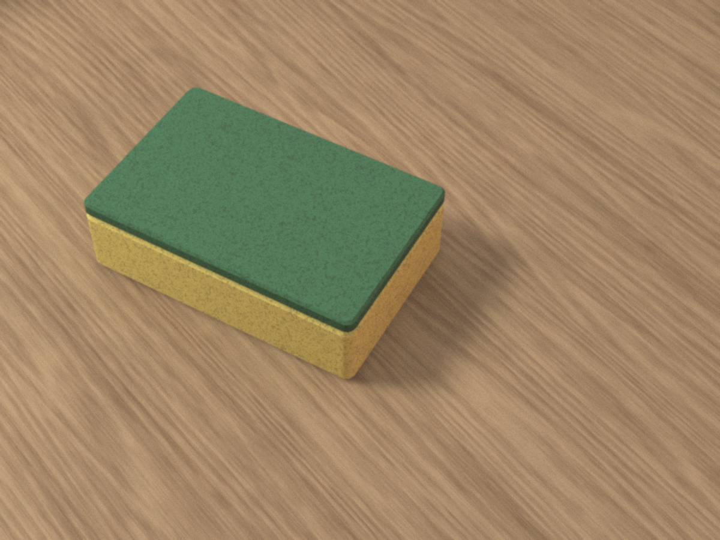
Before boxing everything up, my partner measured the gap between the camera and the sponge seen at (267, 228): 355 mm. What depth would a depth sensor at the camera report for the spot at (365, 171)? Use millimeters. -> Approx. 370 mm.
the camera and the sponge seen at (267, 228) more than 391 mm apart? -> No.
